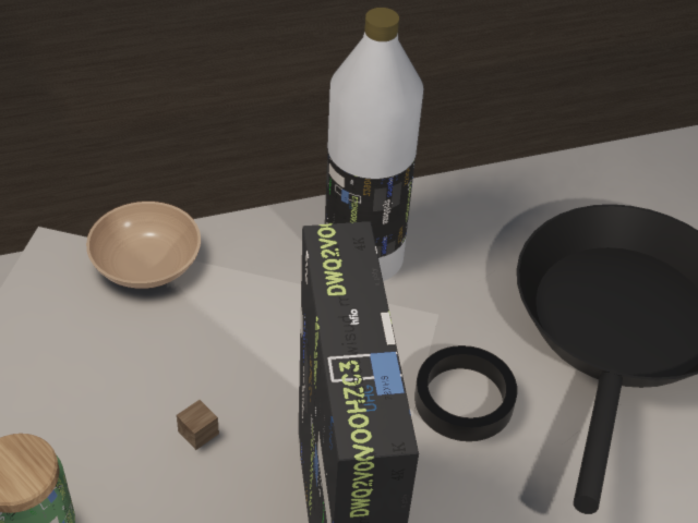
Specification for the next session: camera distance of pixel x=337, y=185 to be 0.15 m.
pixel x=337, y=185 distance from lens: 1.13 m
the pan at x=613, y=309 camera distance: 1.202 m
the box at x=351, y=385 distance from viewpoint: 0.766 m
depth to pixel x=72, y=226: 2.378 m
